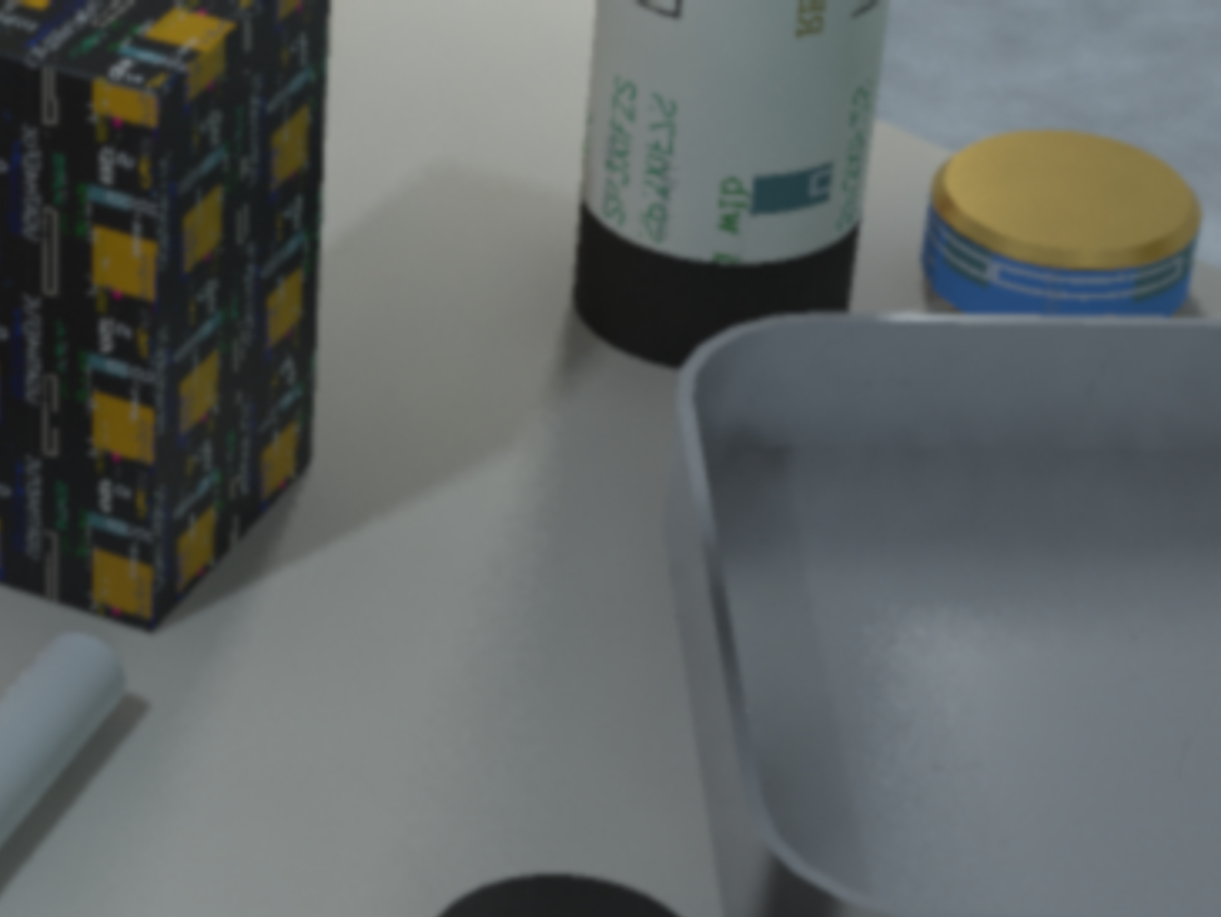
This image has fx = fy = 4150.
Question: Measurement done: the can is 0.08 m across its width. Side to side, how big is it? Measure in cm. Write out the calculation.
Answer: Physical span = 8.0 cm, as given
There's nothing to calculate: the width is 8.0 cm.
